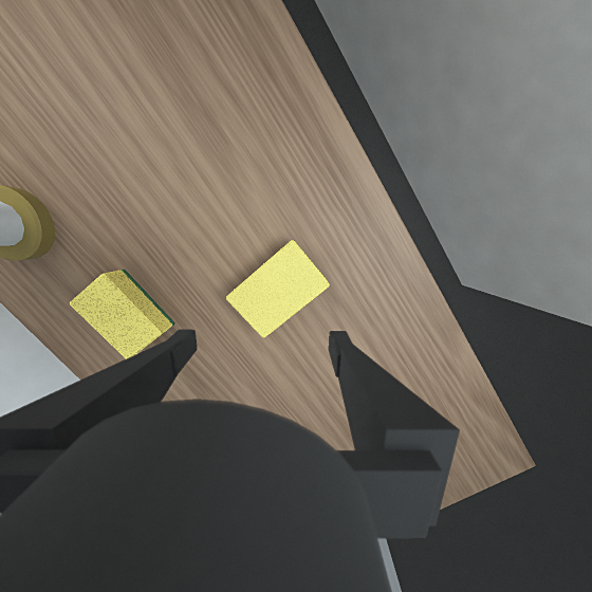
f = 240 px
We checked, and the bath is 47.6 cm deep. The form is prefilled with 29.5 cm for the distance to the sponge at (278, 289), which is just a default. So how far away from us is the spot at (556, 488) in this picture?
128.6 cm
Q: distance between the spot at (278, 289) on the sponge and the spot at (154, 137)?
23.2 cm
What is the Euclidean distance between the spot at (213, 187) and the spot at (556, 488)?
213.1 cm
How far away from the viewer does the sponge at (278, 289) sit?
30.1 cm
